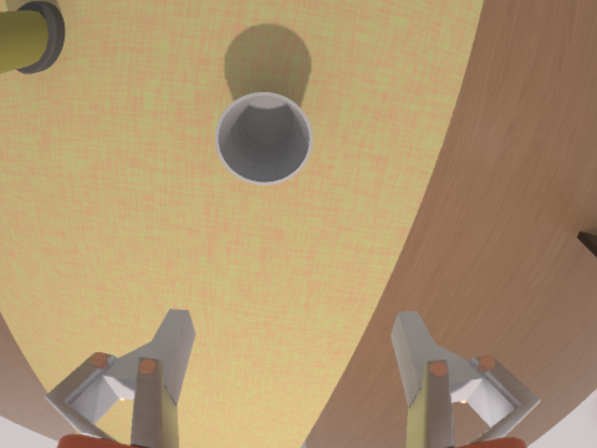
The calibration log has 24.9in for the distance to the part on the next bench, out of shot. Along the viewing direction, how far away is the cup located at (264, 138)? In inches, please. 14in.
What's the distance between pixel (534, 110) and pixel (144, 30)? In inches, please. 55.3in.
